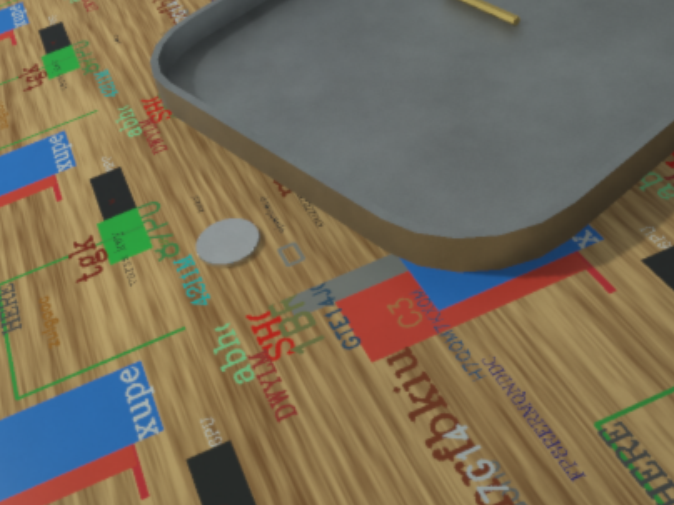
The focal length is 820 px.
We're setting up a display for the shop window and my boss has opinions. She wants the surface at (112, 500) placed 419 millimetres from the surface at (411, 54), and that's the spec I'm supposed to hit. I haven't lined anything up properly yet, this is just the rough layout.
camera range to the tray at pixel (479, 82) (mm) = 343
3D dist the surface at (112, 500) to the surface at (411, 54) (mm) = 230
